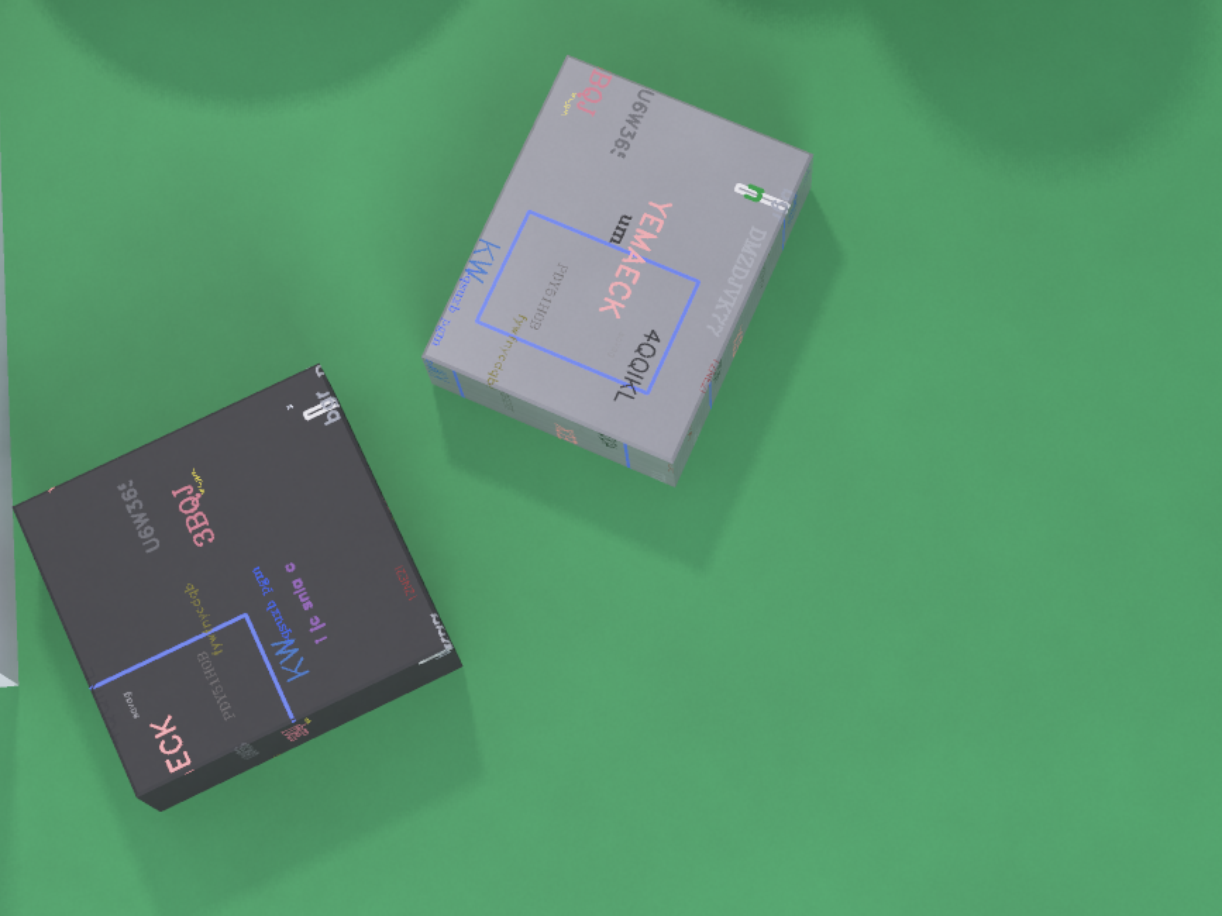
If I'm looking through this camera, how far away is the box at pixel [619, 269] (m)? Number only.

0.677

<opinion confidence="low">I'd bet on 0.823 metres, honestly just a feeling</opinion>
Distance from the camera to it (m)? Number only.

0.677

